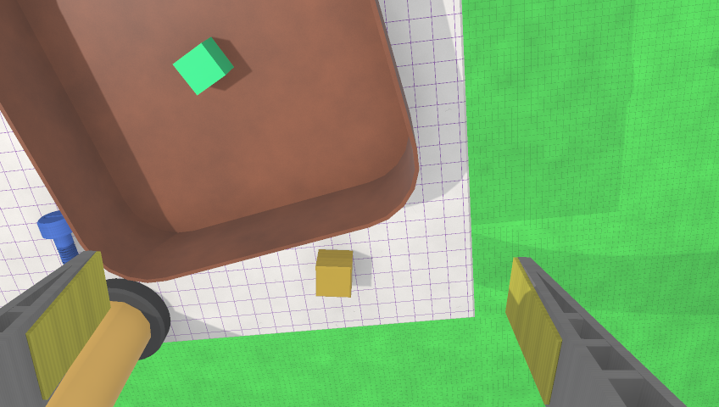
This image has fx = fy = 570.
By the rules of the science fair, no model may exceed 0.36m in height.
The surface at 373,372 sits 1.422m from the camera.
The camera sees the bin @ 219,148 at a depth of 0.496m.
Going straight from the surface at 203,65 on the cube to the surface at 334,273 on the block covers 0.209m.
